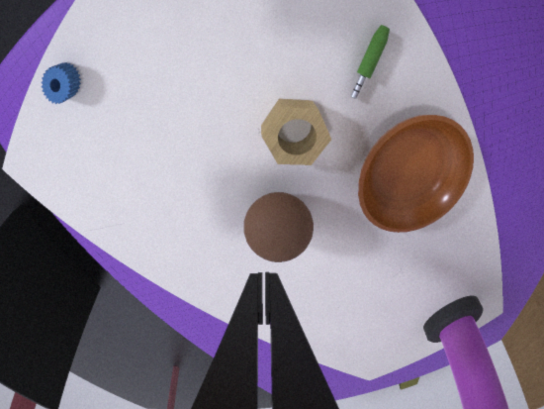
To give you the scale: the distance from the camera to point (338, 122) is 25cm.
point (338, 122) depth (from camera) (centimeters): 25
